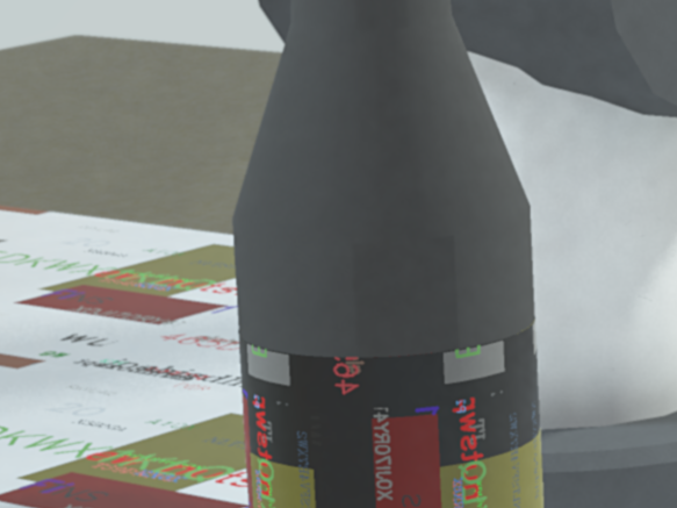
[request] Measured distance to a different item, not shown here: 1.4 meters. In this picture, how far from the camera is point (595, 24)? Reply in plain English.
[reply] Close to 0.996 meters.
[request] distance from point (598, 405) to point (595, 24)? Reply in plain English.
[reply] They're about 0.108 meters apart.
